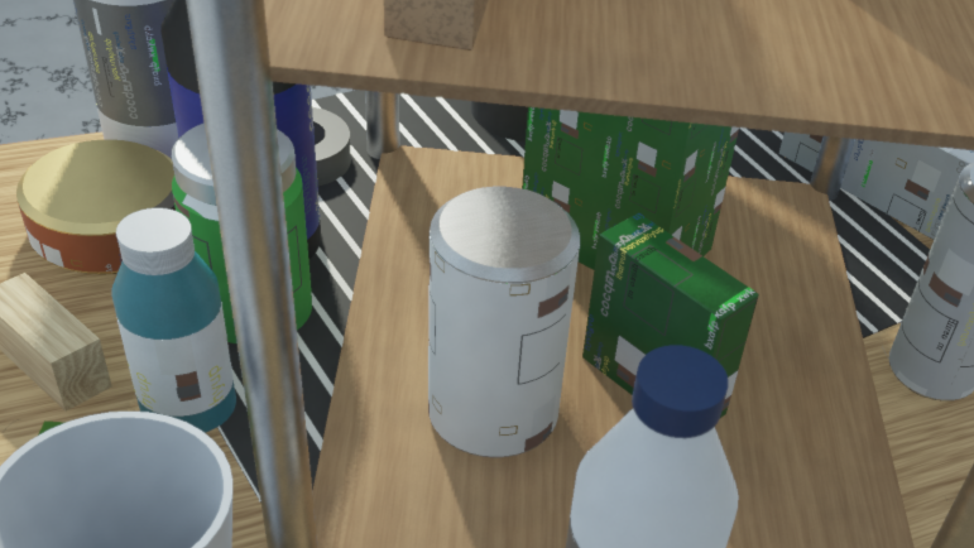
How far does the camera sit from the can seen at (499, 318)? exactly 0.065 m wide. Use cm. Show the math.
Physical size ≈ 6.5 cm (as stated)
Edges: (428, 321), (569, 323)
Size in the image = √((569 − 428)² + (323 − 321)²) = 141 px
Focal length ≈ 1170 px
Depth = focal length × physical size ÷ size in the image = 1170 × 6.5 ÷ 141 = 53.9 cm
